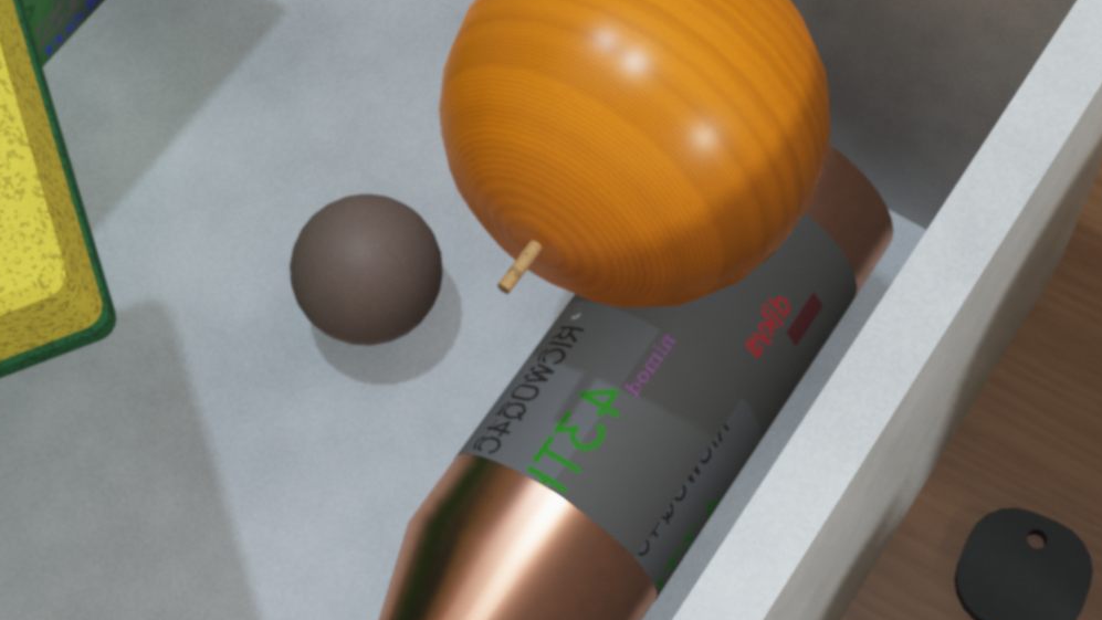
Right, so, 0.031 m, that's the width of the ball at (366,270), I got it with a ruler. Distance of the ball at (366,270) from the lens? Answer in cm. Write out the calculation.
True span = 3.1 cm (from the question)
Endpoints: (290, 269), (442, 269)
Span in the image = 442 - 290 = 152 px
Focal length ≈ 1870 px
Depth = focal length * true span / span in the image = 1870 * 3.1 / 152 = 38.1 cm
